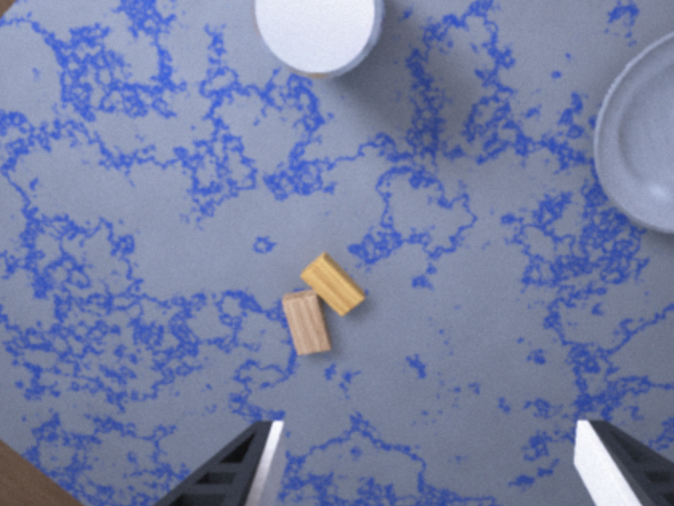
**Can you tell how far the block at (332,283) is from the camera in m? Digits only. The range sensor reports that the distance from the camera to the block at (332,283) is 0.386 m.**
0.386

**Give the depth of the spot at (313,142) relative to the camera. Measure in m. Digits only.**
0.364

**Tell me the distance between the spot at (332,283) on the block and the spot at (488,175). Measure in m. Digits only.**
0.125

